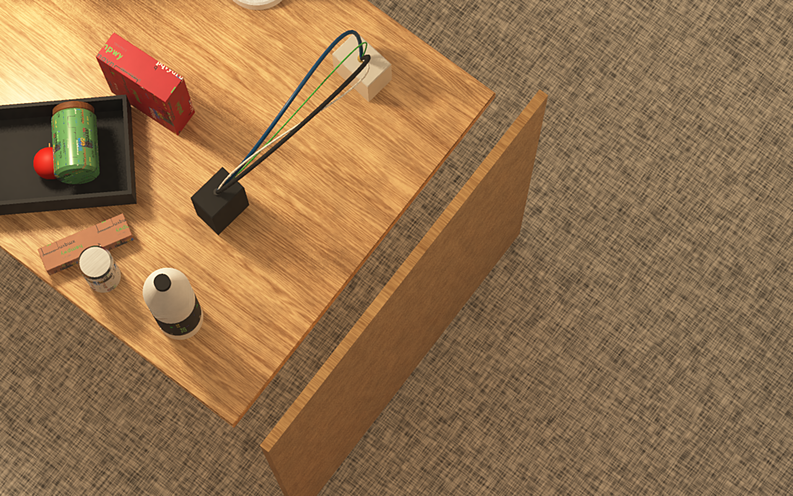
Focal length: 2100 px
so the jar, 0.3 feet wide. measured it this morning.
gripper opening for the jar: 0.3 feet.
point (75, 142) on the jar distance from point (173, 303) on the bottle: 1.5 feet.
